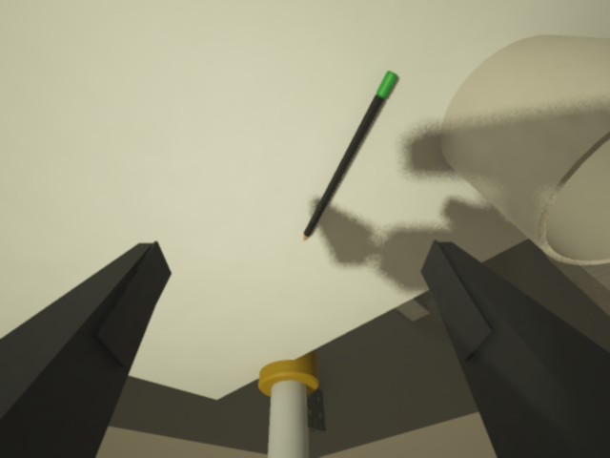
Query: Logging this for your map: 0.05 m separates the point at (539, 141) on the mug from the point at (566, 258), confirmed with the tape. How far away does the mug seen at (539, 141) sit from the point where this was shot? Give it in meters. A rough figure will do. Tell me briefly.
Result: 0.09 m.
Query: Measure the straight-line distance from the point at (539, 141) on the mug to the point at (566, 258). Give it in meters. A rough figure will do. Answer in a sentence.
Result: It comes to 0.05 m.
